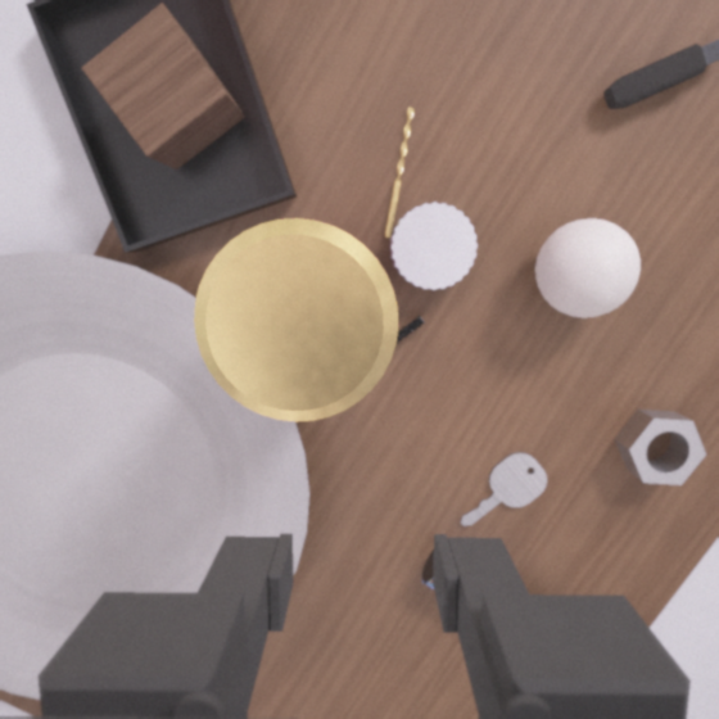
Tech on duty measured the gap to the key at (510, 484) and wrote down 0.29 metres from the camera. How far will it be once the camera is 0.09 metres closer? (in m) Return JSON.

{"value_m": 0.2}

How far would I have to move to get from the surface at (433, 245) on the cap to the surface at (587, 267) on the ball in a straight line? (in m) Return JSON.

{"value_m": 0.064}

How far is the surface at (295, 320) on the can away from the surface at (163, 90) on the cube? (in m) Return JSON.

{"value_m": 0.131}

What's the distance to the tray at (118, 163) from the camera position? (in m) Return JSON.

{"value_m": 0.261}

